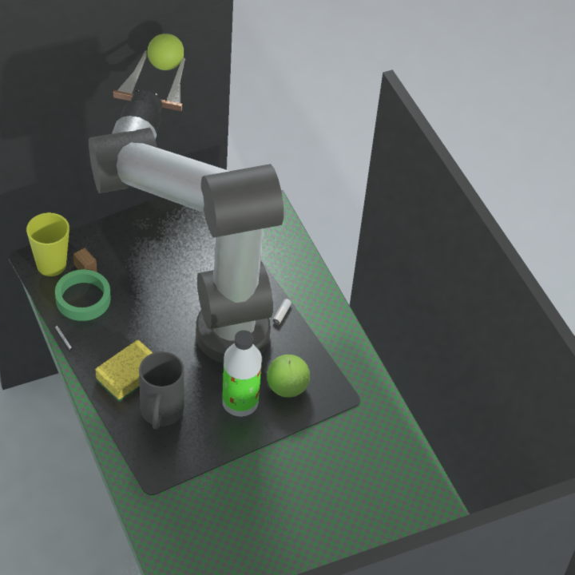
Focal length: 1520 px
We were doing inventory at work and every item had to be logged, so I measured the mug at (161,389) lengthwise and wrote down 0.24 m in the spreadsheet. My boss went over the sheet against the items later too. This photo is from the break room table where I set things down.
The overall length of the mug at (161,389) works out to 0.24 m.
